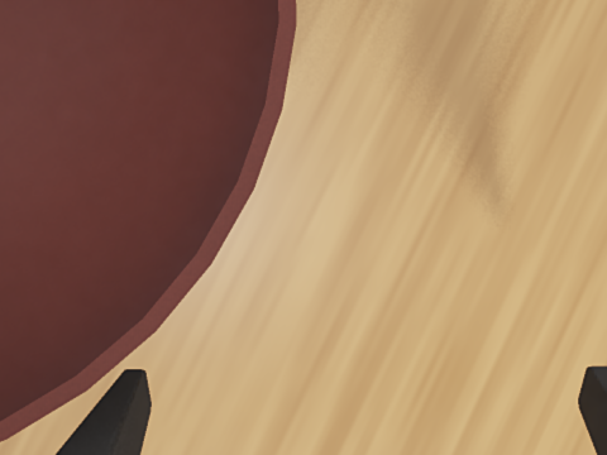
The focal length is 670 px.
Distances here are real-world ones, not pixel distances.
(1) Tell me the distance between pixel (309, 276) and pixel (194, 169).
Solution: Around 44 mm
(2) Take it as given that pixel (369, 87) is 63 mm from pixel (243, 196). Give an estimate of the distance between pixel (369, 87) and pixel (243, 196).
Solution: 63 mm
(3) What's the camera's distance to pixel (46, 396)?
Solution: Around 108 mm
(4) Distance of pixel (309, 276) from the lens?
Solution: Around 161 mm
